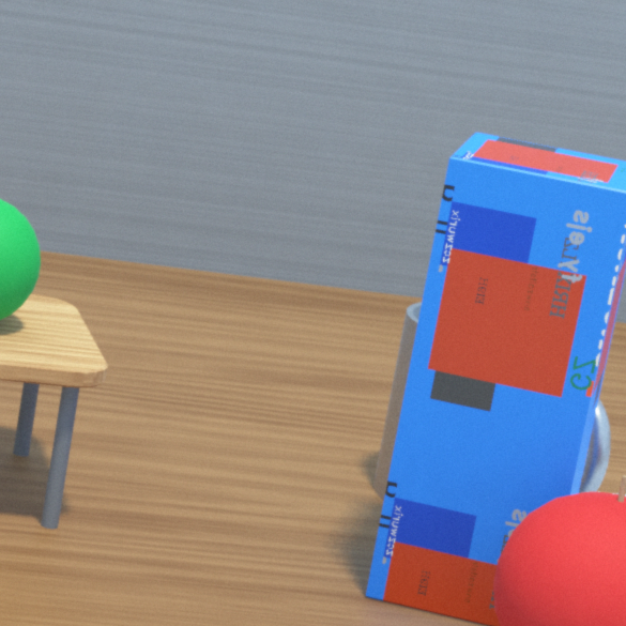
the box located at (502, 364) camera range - 1.11m.
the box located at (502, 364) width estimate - 0.08m.
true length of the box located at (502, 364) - 0.2m.
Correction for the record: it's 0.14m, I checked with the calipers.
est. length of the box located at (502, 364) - 0.14m.
